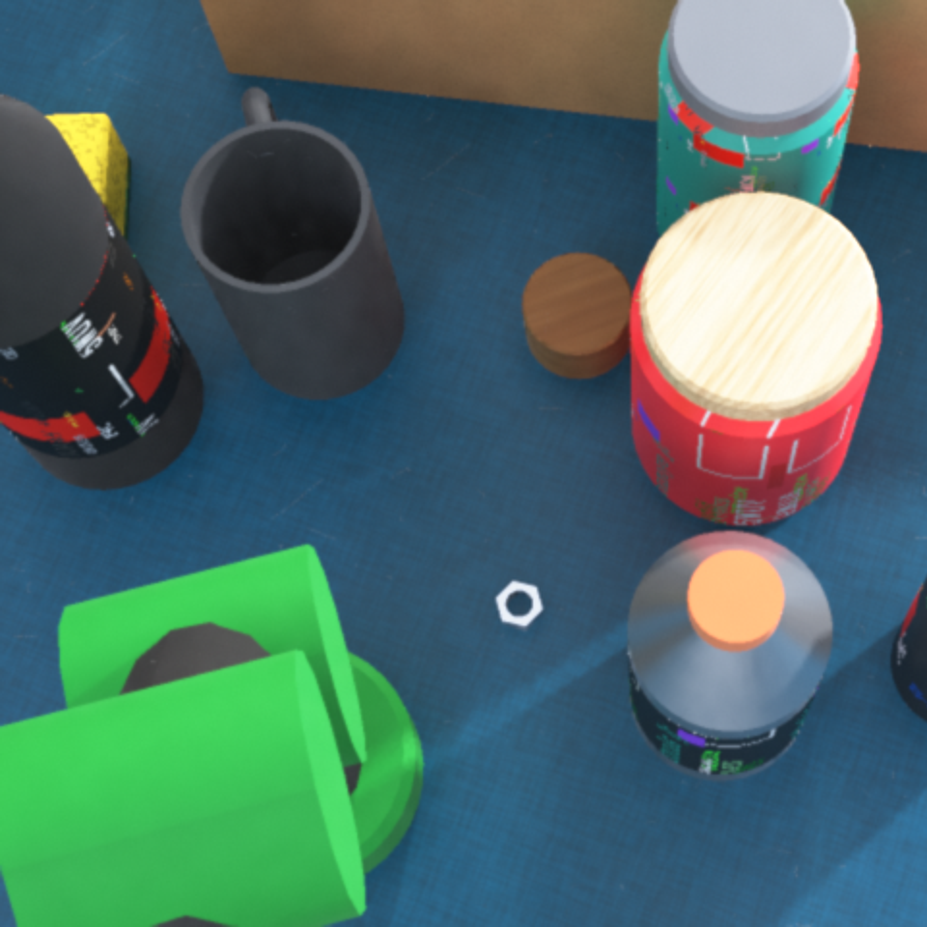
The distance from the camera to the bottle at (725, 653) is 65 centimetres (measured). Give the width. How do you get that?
Depth = 65.0 cm (as stated)
Opposite edges: (628, 655), (829, 655)
Apparent span = 829 − 628 = 201 px
Focal length ≈ 1940 px
Physical span = depth × apparent span / focal length = 65.0 × 201 / 1940 = 6.7 cm
